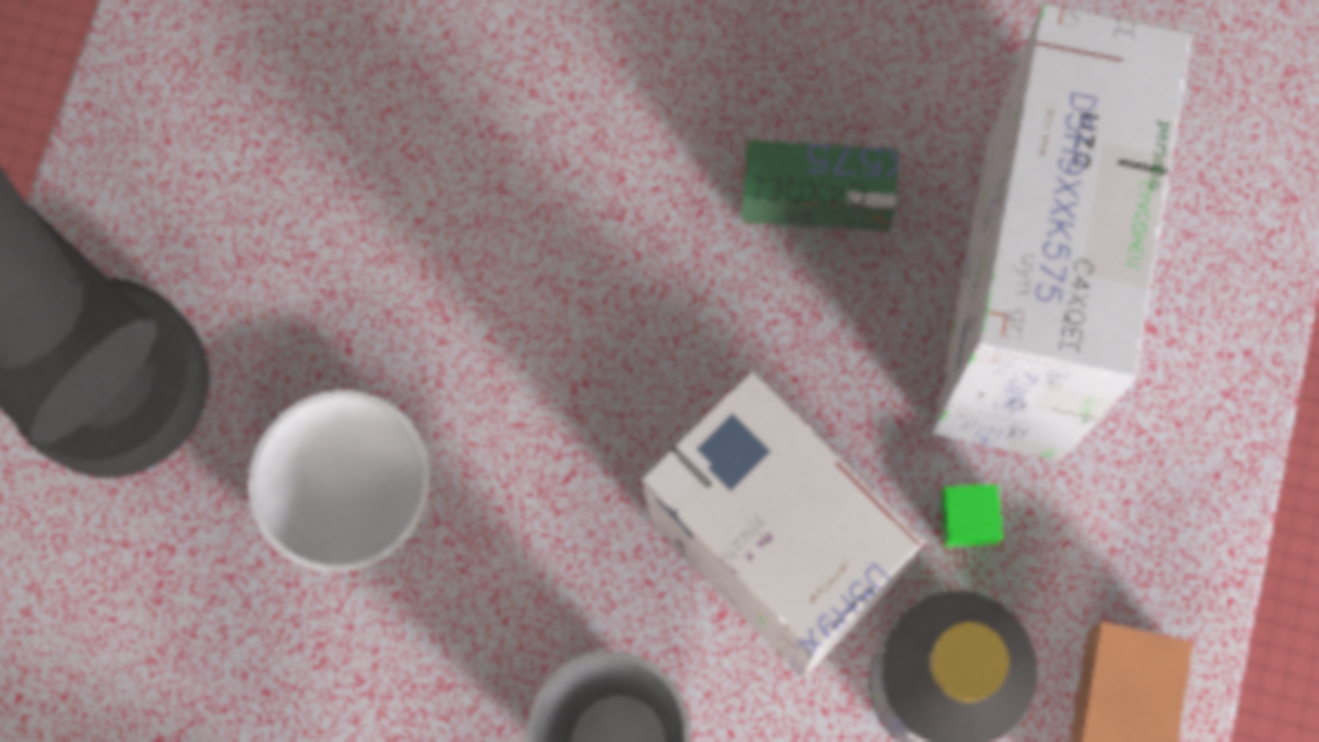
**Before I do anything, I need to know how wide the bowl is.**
That'd be about 0.082 metres.

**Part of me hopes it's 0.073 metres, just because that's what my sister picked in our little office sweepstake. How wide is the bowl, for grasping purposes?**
It's about 0.082 metres across.

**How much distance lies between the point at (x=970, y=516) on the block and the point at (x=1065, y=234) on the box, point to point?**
Estimated: 0.207 metres.

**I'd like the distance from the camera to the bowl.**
It's about 1.12 metres away.

